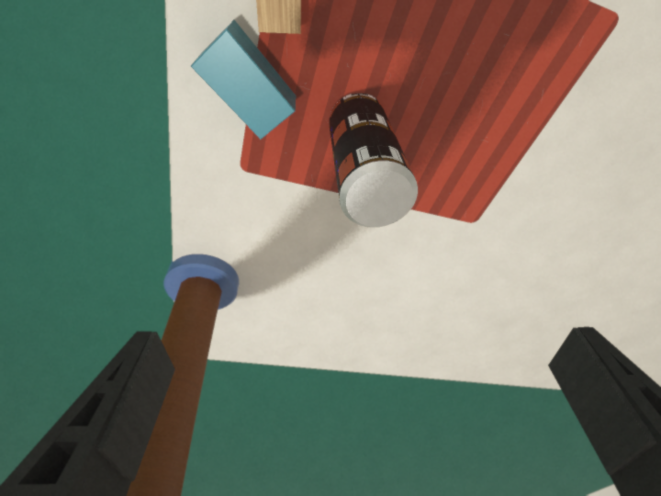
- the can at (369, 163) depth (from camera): 22.3 cm
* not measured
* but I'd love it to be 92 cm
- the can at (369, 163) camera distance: 22.3 cm
